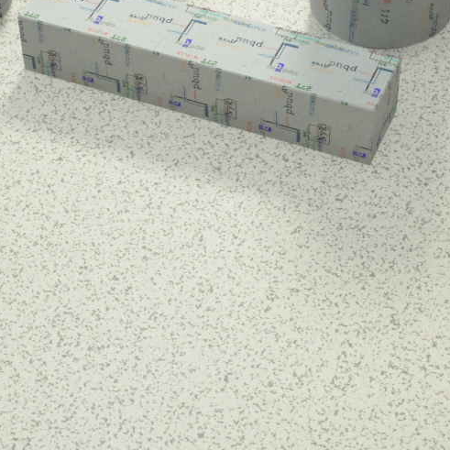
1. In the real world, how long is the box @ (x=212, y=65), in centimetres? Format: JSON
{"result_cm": 20.9}
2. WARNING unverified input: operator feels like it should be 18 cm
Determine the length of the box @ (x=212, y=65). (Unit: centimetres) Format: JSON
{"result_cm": 20.9}
